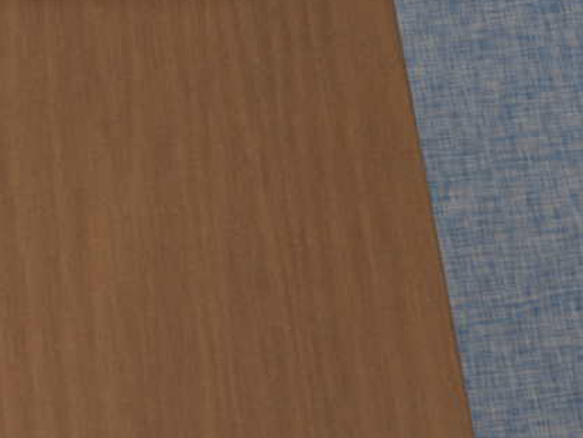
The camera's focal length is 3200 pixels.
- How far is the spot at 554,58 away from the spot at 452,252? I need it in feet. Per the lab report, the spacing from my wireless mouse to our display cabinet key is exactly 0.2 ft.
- 0.7 ft.
